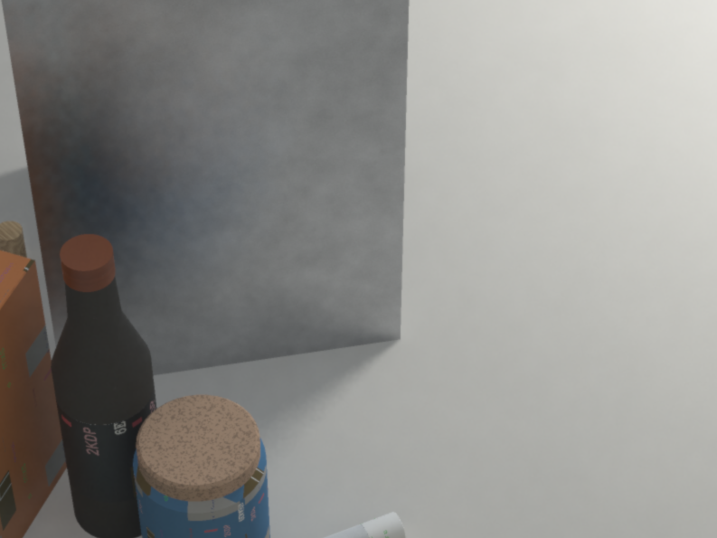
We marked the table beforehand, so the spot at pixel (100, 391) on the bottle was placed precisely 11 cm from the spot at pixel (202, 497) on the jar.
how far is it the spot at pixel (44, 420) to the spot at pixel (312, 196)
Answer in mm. 281
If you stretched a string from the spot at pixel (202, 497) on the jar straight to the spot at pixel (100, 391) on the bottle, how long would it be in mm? 110
